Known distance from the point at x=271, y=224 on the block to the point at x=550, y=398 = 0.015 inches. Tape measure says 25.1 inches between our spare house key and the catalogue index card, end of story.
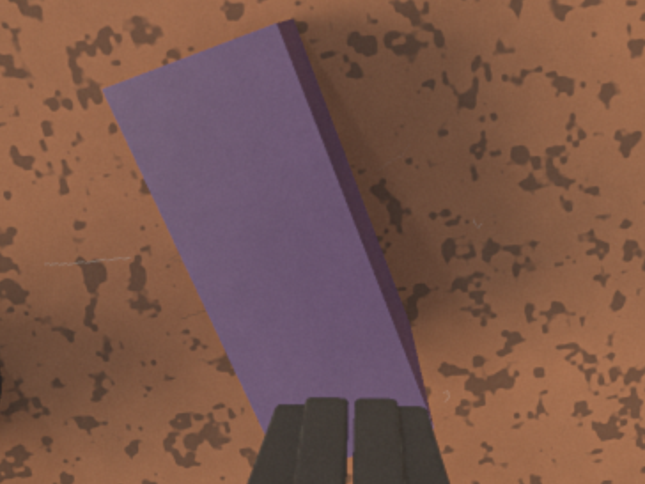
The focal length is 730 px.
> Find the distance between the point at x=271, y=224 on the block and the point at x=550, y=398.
About 4.6 inches, going by the photo. Is 0.015 inches a typo?
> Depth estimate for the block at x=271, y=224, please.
5.8 inches
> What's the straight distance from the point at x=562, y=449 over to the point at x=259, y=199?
5.4 inches
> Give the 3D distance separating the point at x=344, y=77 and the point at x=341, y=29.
0.5 inches
